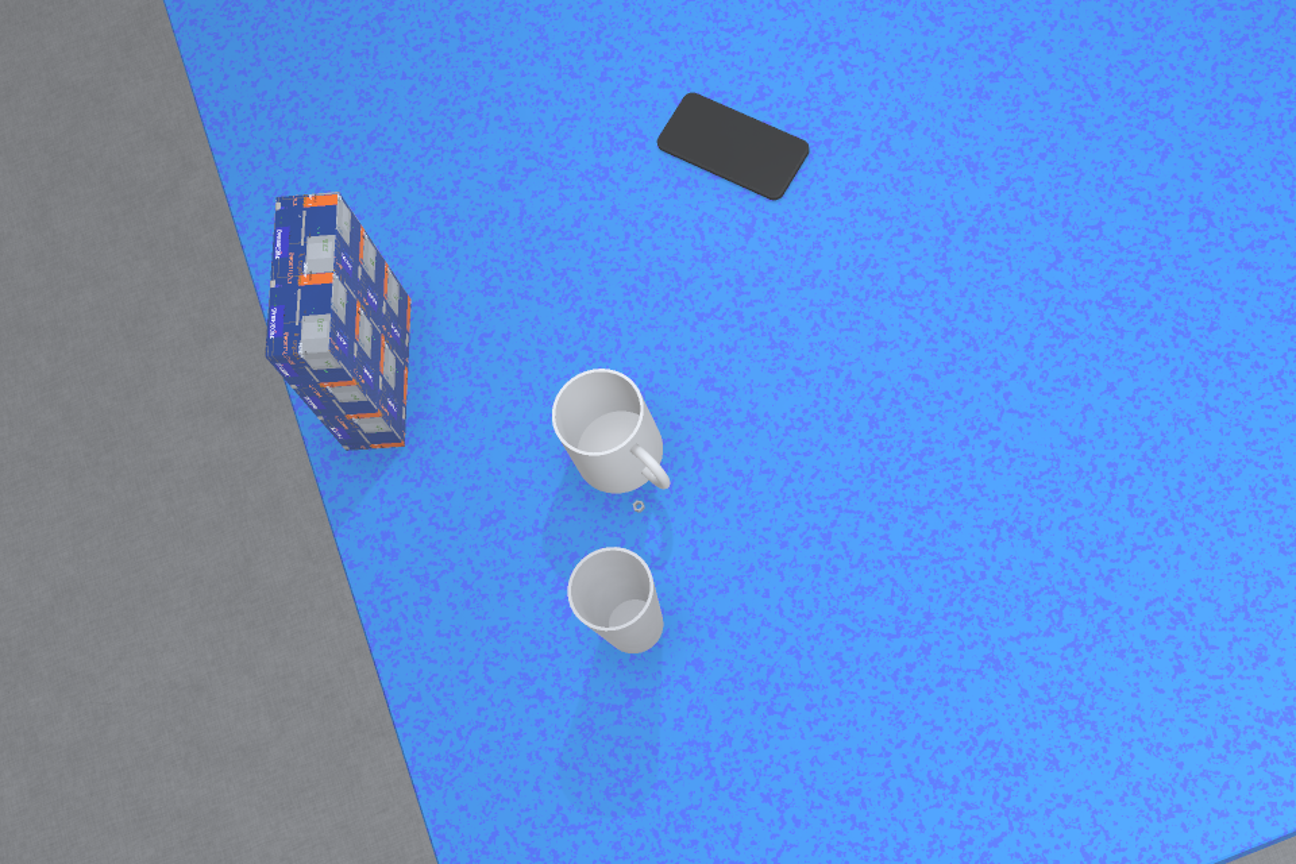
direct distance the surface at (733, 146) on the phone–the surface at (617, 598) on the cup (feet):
1.6
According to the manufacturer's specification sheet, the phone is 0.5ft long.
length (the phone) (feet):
0.5
